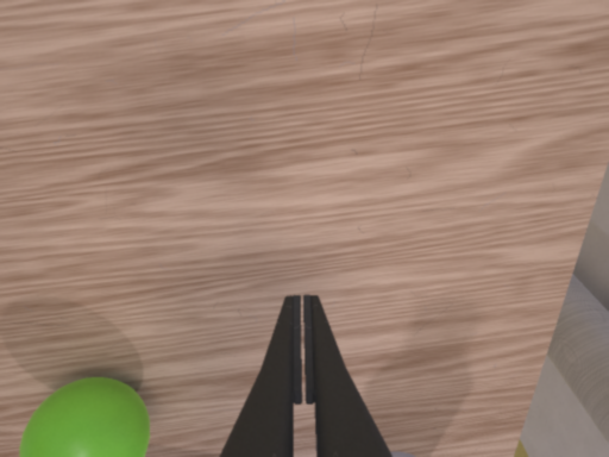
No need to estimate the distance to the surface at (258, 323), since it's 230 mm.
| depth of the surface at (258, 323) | 230 mm |
